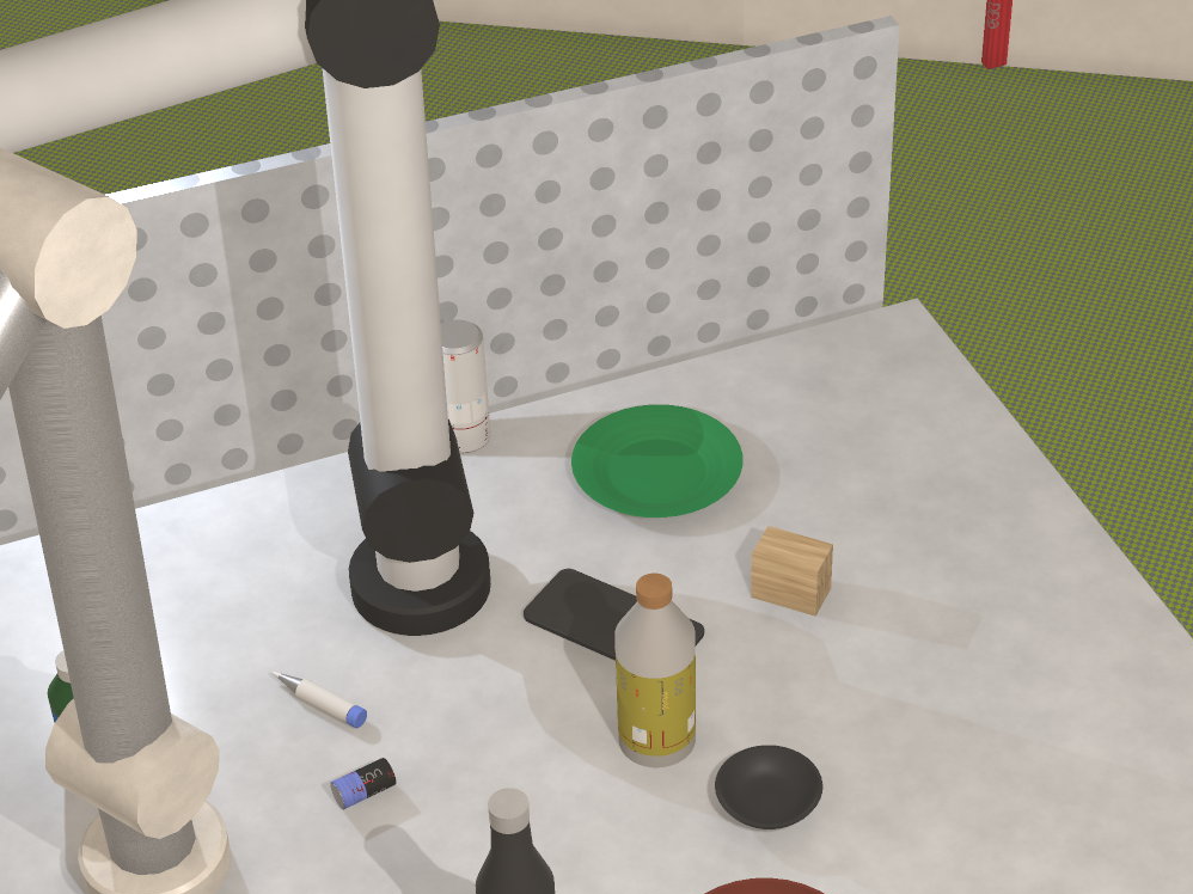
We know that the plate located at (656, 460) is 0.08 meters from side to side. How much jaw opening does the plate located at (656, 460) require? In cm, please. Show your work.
True size ≈ 8.0 cm (your figure)
Answer: 8.0 cm
